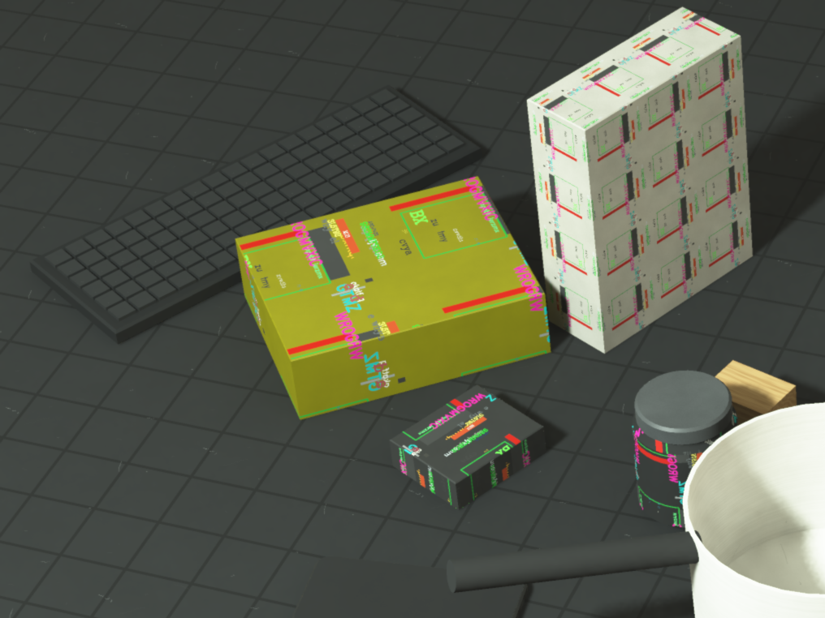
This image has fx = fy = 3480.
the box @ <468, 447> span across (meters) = 0.1
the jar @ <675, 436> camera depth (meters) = 2.4
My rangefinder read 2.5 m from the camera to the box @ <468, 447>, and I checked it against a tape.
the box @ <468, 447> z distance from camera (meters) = 2.5
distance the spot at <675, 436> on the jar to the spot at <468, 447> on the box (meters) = 0.2
